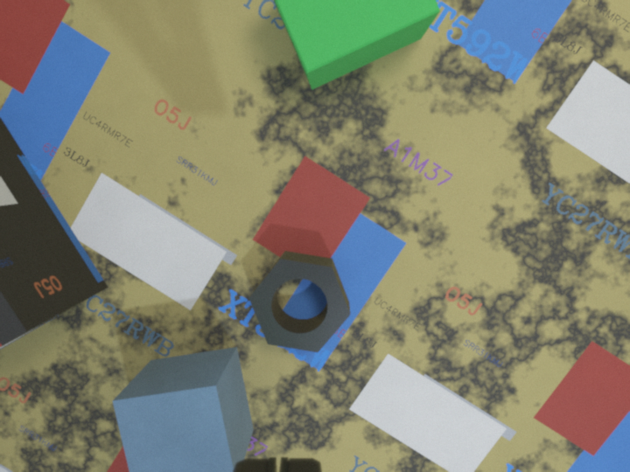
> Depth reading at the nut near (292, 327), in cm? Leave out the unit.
22.7
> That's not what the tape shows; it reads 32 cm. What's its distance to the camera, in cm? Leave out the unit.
32
